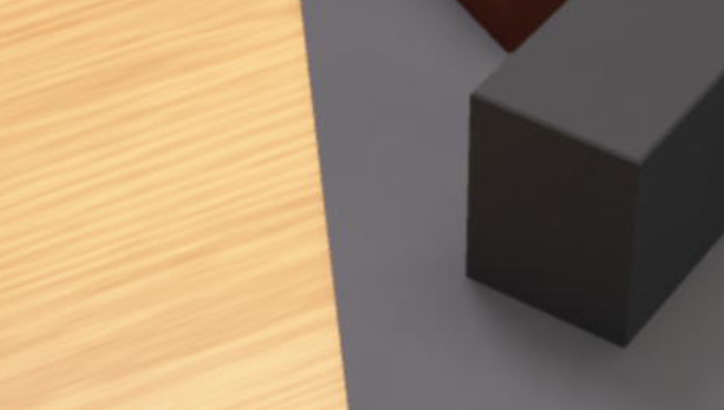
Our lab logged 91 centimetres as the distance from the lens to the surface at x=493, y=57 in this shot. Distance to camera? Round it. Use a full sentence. The distance from the camera to the surface at x=493, y=57 is 91 centimetres.
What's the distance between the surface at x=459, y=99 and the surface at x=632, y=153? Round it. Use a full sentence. Measured in 3D, the distance from the surface at x=459, y=99 to the surface at x=632, y=153 is 15 centimetres.
